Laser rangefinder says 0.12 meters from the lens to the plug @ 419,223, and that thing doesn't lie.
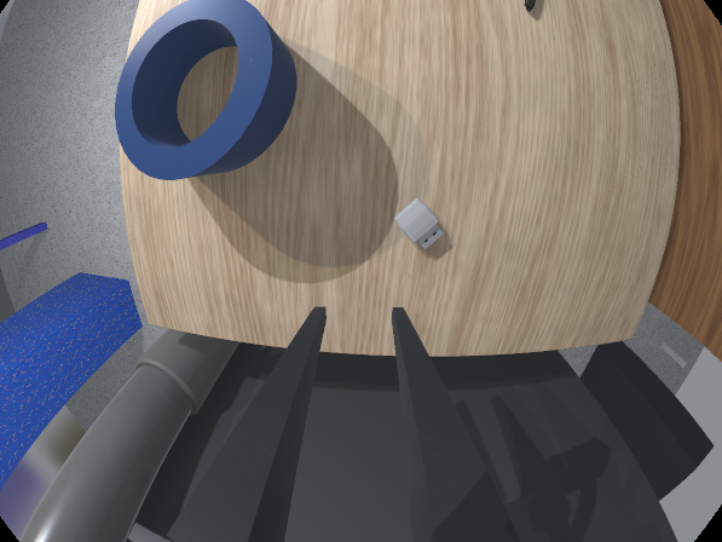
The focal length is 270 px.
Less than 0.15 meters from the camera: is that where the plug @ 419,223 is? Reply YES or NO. YES
